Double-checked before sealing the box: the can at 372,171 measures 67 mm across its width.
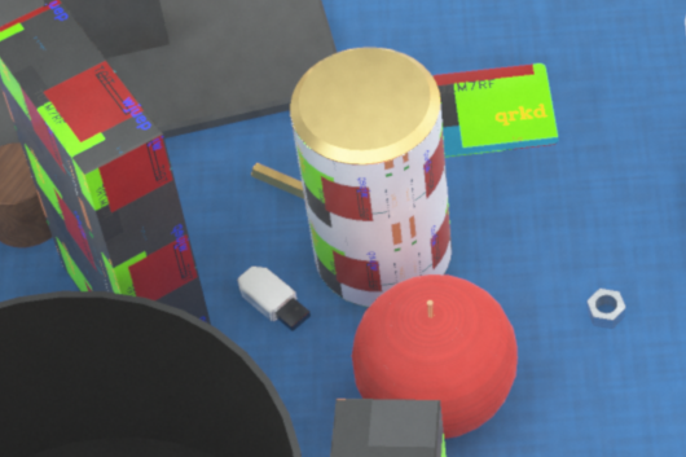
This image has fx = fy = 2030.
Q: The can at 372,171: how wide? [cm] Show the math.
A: True span = 6.7 cm (as stated)
Answer: 6.7 cm
